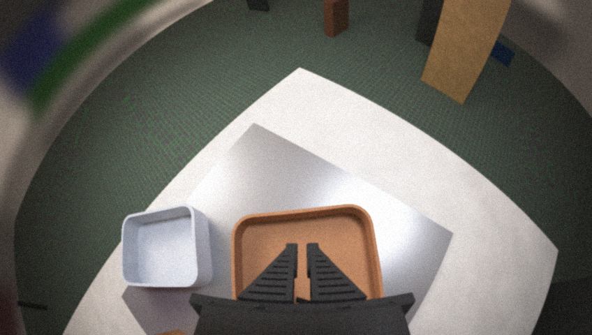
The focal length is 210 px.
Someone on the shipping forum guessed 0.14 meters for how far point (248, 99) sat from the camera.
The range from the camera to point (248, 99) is 1.5 meters.
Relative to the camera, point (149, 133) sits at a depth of 1.51 meters.
